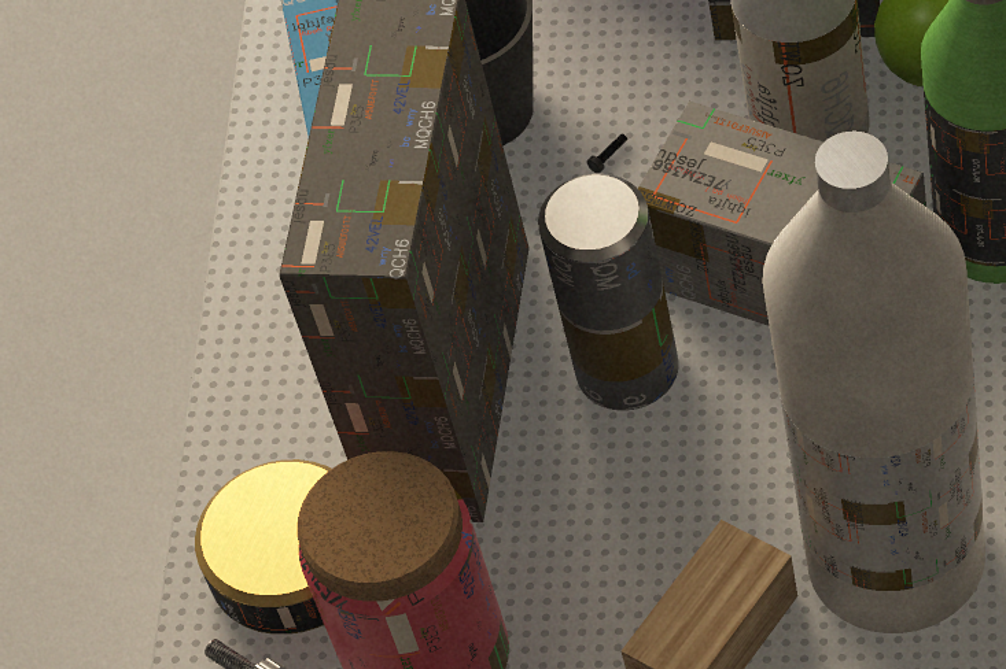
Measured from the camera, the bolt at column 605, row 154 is 172 cm away.
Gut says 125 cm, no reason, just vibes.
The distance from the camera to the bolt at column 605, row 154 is 172 cm.
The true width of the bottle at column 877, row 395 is 9 cm.
